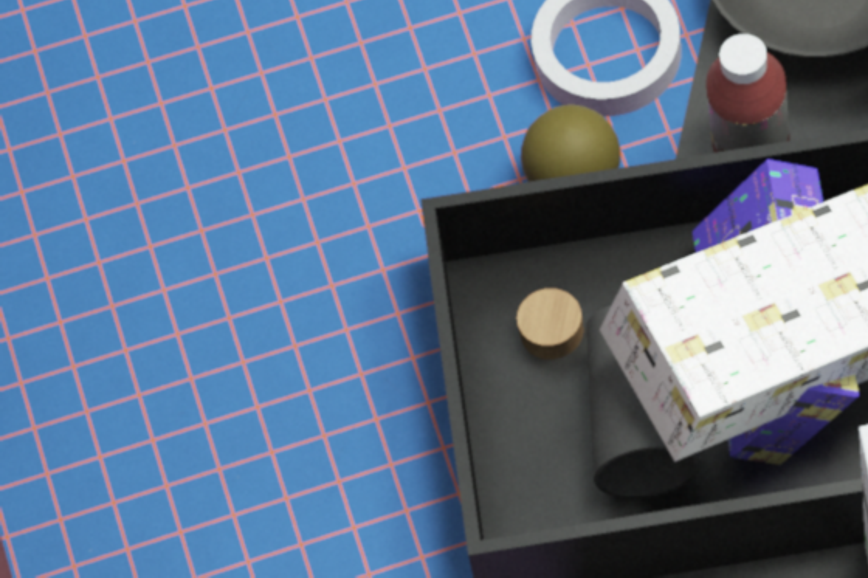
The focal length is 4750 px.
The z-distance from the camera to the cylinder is 3.1 m.
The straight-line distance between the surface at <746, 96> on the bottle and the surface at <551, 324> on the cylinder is 0.2 m.
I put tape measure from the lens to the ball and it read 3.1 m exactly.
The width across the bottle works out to 0.05 m.
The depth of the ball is 3.1 m.
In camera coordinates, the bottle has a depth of 3.09 m.
